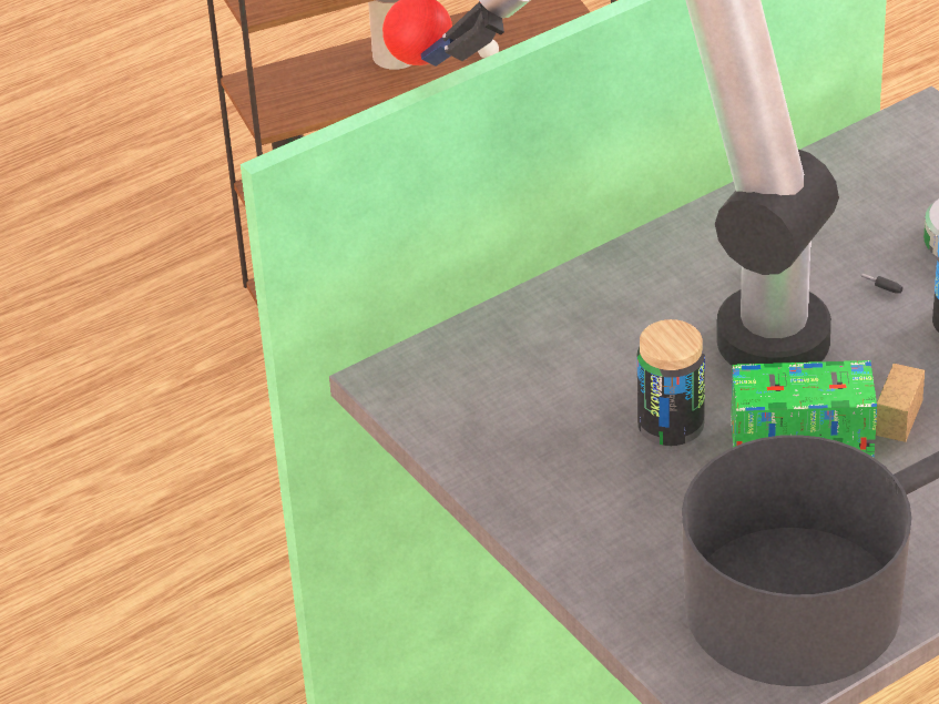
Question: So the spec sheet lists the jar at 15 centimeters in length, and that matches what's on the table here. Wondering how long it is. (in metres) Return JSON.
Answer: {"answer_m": 0.15}

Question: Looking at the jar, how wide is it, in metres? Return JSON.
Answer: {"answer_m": 0.08}

